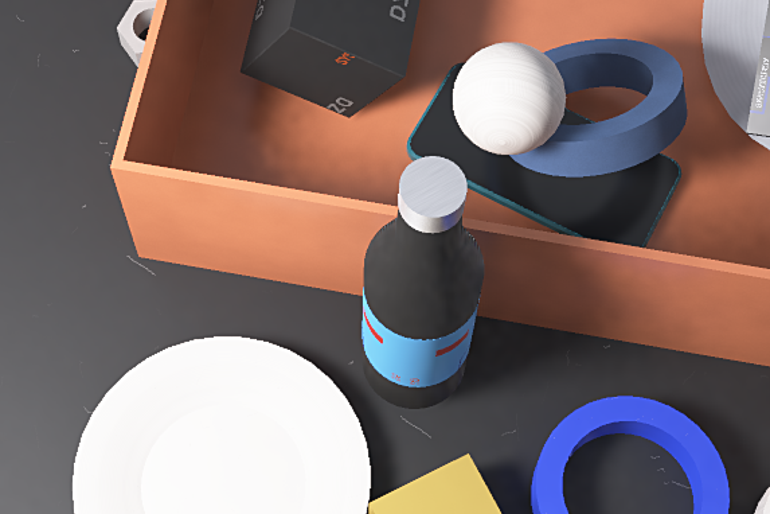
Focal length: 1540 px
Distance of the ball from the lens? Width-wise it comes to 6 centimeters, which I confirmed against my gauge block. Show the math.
Physical span = 6.0 cm (as stated)
Opposite edges: (453, 98), (565, 98)
Apparent span = 565 - 453 = 112 px
Distance = focal length * physical span / apparent span = 1540 * 6.0 / 112 = 82.5 cm
